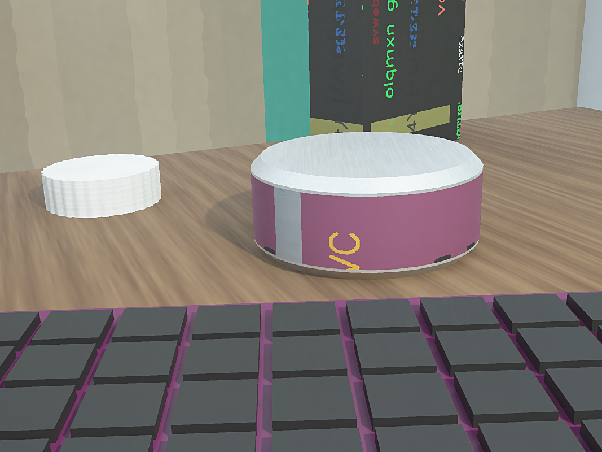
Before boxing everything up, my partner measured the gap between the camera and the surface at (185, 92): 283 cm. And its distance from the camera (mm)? 2830
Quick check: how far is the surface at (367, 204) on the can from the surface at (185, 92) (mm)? 2727
